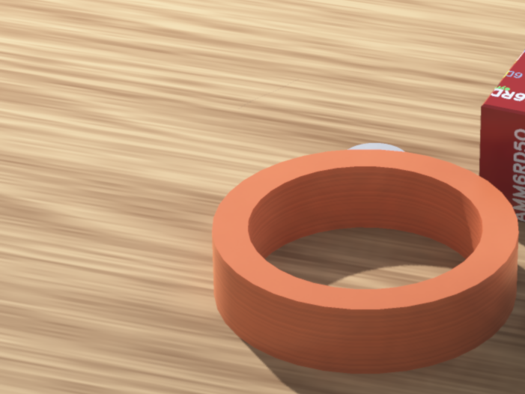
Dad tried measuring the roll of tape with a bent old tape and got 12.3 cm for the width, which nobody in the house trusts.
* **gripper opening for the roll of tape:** 9.7 cm.
